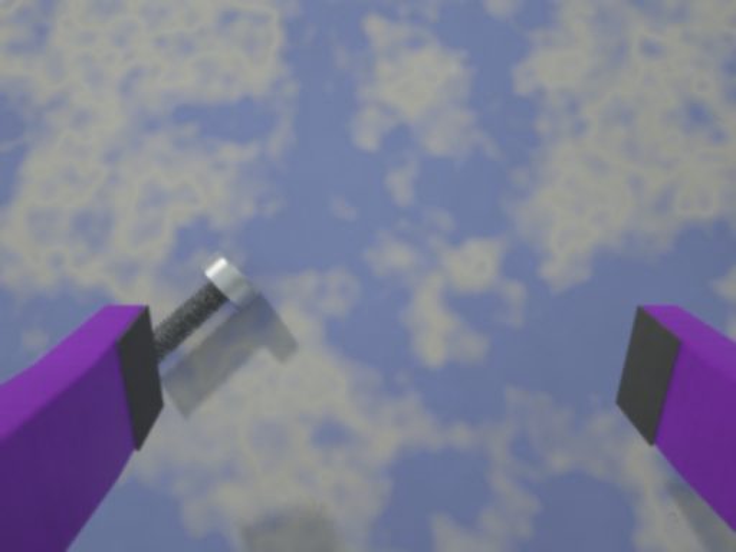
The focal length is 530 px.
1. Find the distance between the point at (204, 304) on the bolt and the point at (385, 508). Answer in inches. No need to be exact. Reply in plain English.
The straight-line distance between the point at (204, 304) on the bolt and the point at (385, 508) is 3 in.
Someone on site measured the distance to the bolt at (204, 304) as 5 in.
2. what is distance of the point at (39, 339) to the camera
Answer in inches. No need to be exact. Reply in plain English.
In camera coordinates, the point at (39, 339) has a depth of 5 in.
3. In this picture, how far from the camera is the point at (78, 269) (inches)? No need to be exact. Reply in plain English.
The distance from the camera to the point at (78, 269) is 6 in.
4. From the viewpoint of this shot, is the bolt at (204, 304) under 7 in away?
Yes
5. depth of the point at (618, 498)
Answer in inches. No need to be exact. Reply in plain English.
The distance from the camera to the point at (618, 498) is 5 in.
